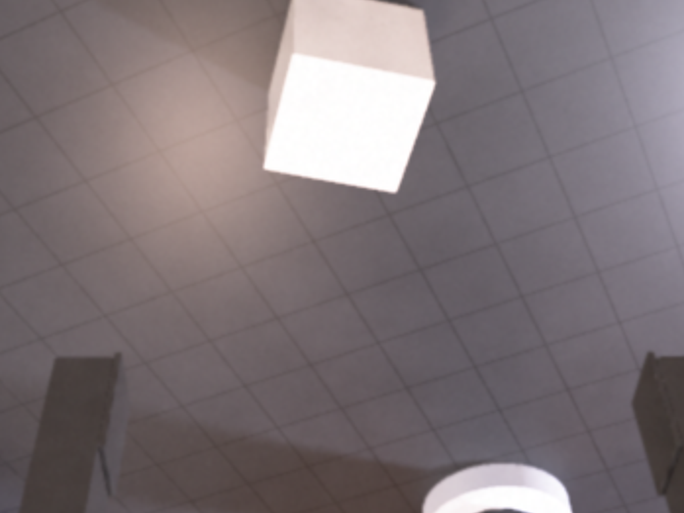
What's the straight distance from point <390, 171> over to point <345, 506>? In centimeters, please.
31.3cm
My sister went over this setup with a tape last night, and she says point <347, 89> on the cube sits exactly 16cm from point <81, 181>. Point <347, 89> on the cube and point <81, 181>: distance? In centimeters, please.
16cm
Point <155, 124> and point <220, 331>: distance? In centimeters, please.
13.6cm
